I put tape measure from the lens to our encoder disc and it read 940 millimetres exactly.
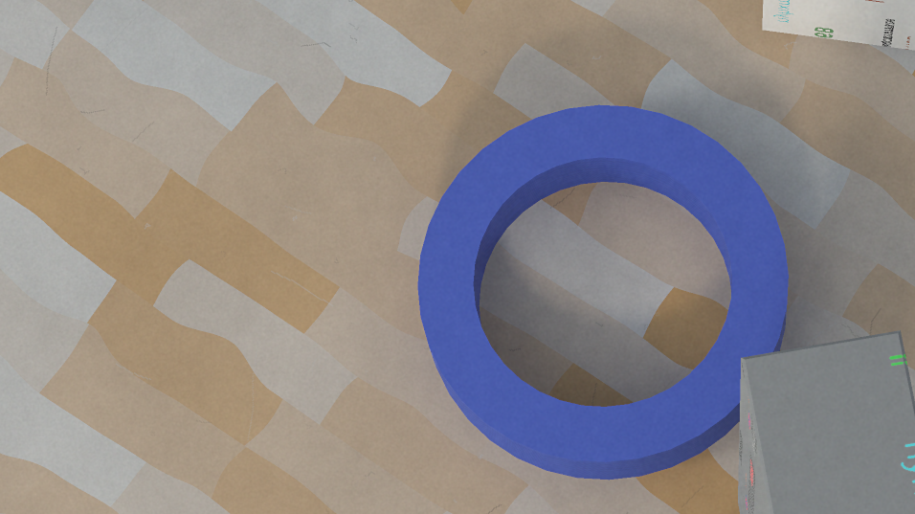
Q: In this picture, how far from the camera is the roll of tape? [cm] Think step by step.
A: Actual size ≈ 10.8 cm
Edges: (418, 282), (785, 302)
Apparent size = √((785 − 418)² + (302 − 282)²) = 368 px
Focal length ≈ 3220 px
Depth = focal length × actual size ÷ apparent size = 3220 × 10.8 ÷ 368 = 94.5 cm
